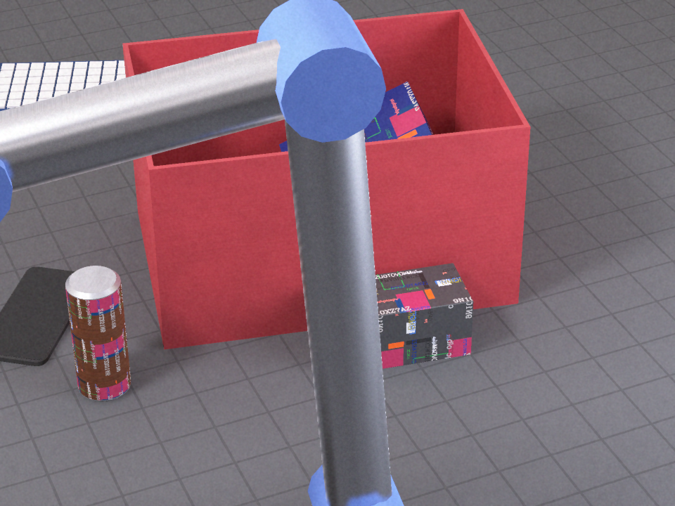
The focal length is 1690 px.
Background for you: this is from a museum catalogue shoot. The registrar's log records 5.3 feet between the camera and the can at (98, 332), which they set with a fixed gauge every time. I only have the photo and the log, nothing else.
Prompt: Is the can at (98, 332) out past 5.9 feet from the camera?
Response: No

